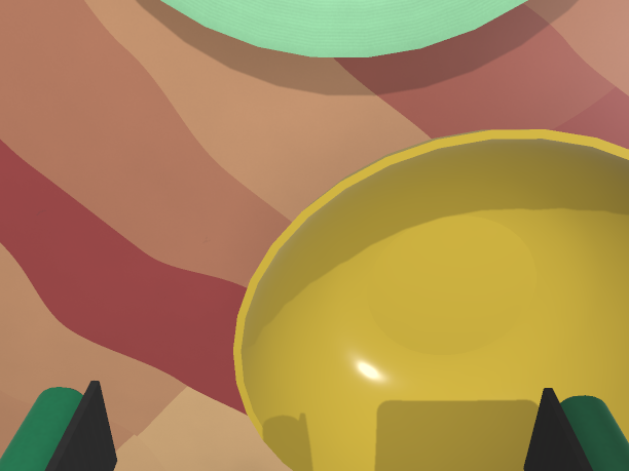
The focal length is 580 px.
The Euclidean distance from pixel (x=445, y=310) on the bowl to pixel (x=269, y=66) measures 0.138 m.
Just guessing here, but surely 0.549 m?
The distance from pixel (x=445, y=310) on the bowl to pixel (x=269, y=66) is 0.138 m.
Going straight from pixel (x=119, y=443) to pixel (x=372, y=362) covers 0.154 m.
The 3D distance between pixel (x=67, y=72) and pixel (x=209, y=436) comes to 0.204 m.
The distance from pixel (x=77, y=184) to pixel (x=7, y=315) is 0.085 m.
